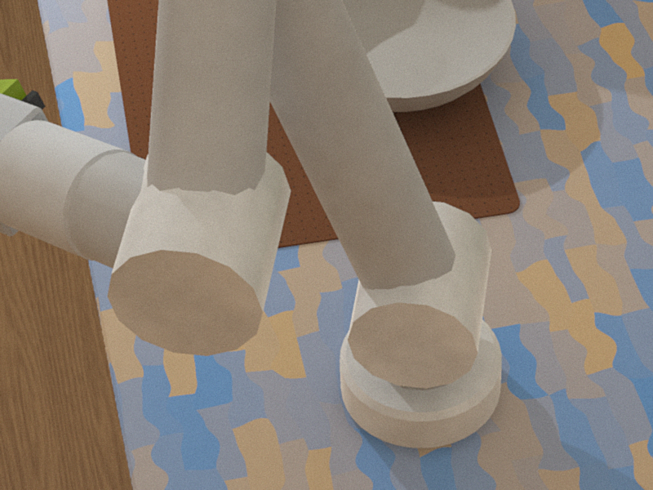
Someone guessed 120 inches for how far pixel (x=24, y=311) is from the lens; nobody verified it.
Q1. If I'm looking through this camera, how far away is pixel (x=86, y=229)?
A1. 41.8 inches

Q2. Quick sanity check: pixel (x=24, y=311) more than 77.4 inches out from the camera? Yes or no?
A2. Yes

